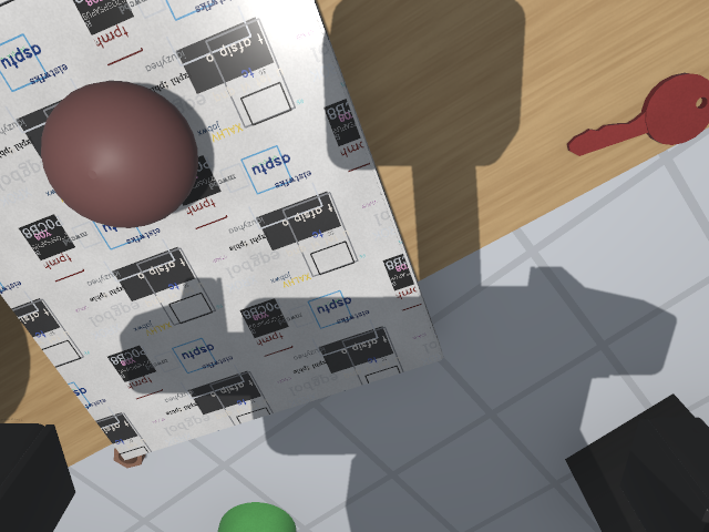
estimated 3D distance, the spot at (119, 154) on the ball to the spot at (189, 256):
6.2 centimeters.
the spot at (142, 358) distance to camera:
21.2 centimeters.
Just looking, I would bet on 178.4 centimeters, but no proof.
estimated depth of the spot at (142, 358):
21.2 centimeters.
